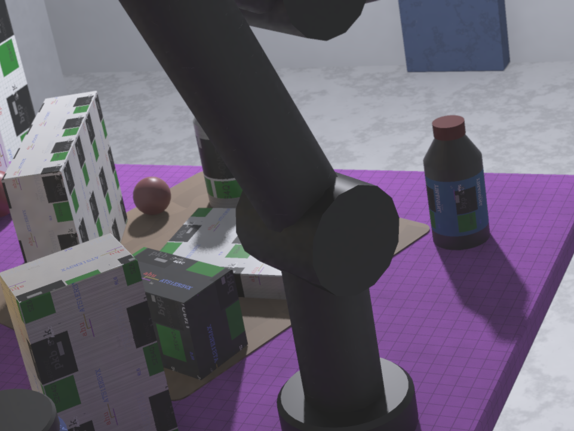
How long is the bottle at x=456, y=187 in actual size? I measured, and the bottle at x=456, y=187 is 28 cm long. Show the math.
Actual span ≈ 28.0 cm (your figure)
There's nothing to calculate: the length is 28.0 cm.
